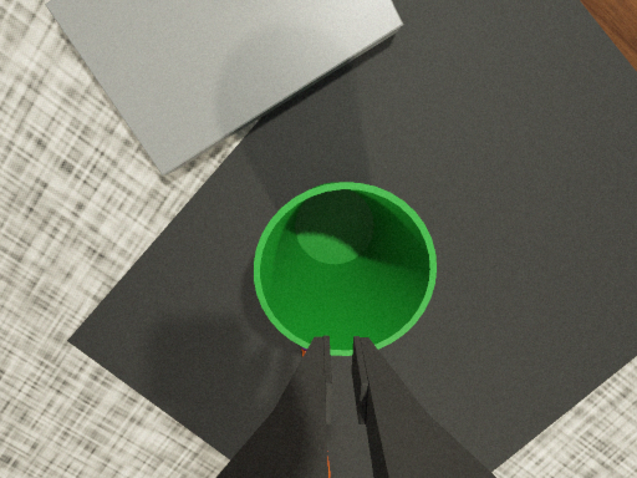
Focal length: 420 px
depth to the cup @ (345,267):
28.2 cm
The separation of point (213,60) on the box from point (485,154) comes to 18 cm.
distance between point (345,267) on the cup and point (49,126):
21.1 cm
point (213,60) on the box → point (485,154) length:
18 cm
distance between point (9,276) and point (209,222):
14.8 cm
